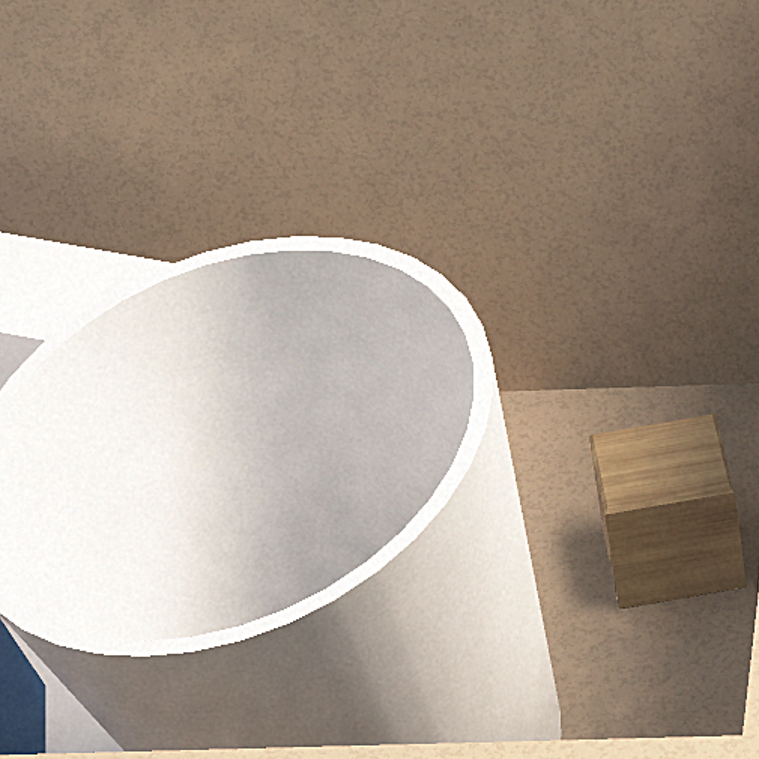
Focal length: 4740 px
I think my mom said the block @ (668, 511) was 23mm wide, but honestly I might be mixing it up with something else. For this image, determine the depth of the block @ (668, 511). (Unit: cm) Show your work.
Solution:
Physical size ≈ 2.4 cm
Edge pixels: (601, 522), (733, 500)
Size in pixels = √((733 - 601)² + (522 - 500)²) = 134 px
Distance from the camera = focal length · physical size / size in pixels = 4740 · 2.4 / 134 = 84.9 cm
